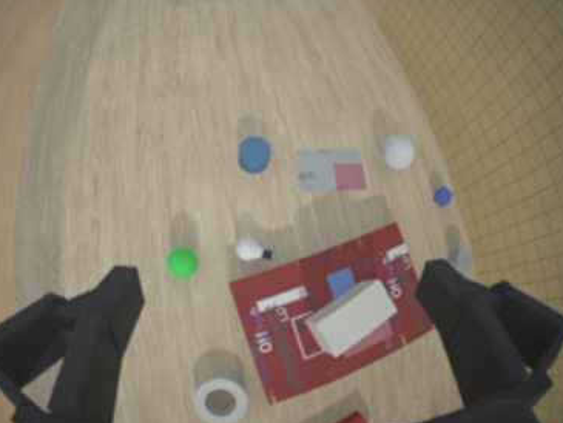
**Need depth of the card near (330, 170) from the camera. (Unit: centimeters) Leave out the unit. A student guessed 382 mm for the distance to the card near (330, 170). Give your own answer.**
36.9

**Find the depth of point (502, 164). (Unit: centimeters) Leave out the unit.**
57

